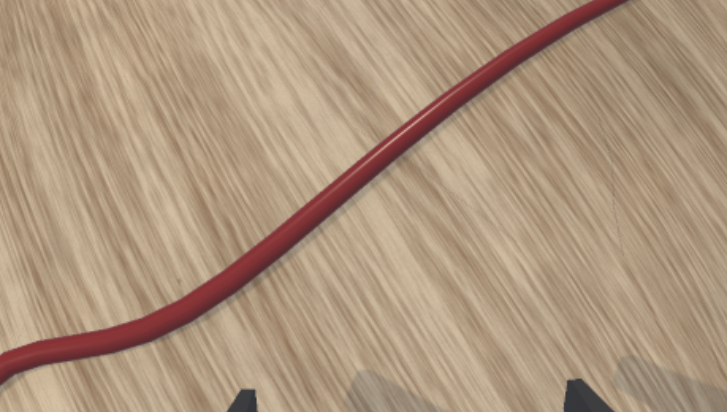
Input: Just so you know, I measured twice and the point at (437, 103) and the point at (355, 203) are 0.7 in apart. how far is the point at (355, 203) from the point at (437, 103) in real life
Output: 0.7 in.
